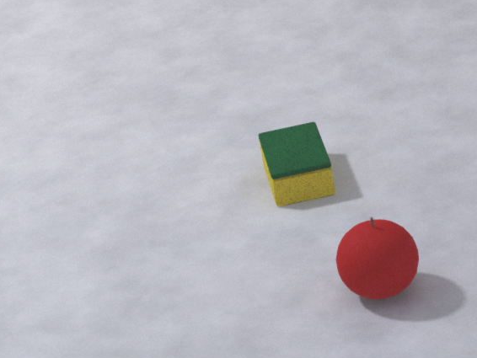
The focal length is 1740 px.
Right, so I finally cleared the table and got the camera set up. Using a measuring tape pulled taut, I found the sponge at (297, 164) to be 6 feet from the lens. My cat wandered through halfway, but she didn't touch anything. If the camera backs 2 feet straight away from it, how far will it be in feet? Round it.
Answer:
8
